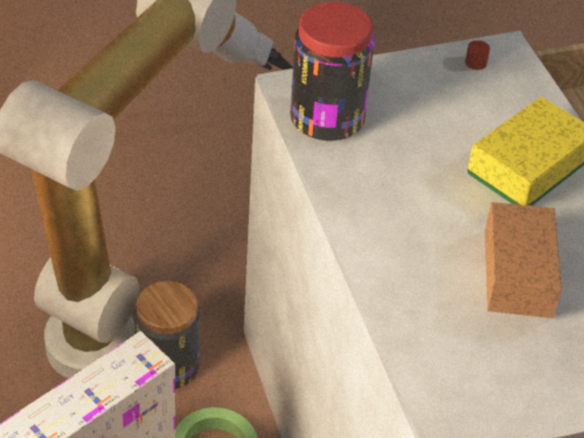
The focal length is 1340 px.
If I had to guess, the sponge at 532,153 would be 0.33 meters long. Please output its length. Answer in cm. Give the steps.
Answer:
Distance ≈ 135.6 cm
Edge pixels: (487, 187), (576, 118)
Size in pixels = √((576 − 487)² + (187 − 118)²) = 113 px
Actual size = distance × size in pixels ÷ focal length = 135.6 × 113 ÷ 1340 = 11.4 cm
